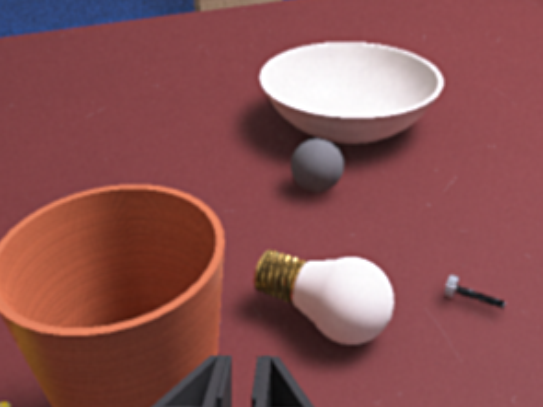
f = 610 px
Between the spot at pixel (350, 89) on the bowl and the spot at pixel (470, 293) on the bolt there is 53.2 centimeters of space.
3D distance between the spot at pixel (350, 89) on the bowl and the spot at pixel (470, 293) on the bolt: 53.2 centimeters
